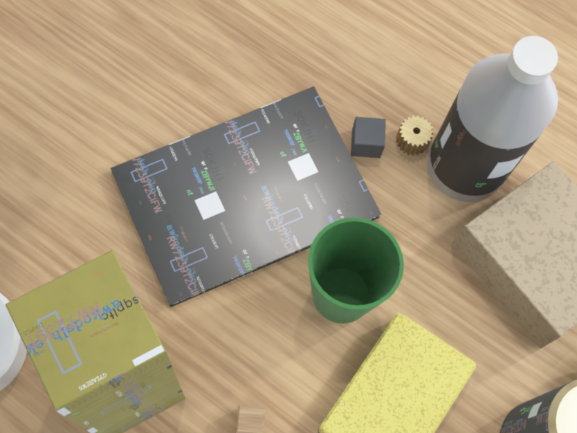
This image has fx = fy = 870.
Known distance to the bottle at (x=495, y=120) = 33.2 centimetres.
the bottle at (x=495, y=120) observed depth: 33.2 centimetres
